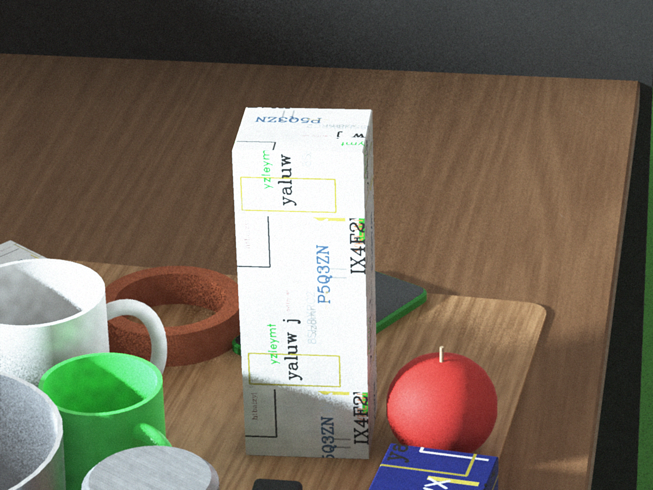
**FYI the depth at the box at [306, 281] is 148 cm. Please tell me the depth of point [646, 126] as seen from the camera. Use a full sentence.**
Point [646, 126] sits 207 cm from the camera.

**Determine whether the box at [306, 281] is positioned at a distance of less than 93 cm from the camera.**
no

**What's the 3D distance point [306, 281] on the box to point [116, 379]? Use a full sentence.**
The straight-line distance between point [306, 281] on the box and point [116, 379] is 13 cm.

